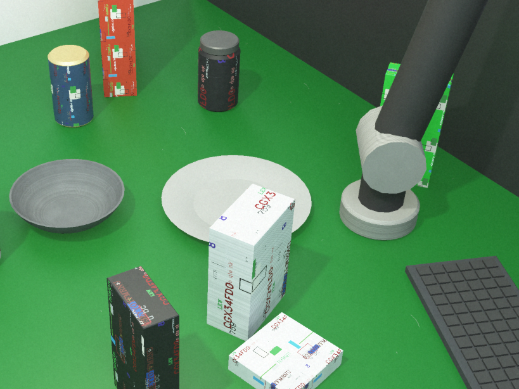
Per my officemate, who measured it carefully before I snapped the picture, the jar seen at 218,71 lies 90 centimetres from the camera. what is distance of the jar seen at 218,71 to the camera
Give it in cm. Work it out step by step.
Distance from the camera = 90.0 cm (given)
Answer: 90.0 cm
